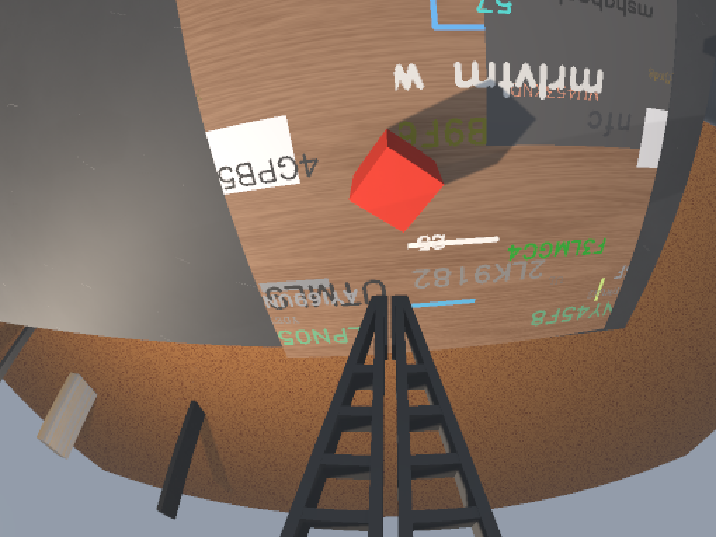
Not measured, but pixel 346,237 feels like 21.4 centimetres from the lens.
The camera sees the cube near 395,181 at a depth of 16.6 centimetres.
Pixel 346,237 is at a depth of 22.7 centimetres.
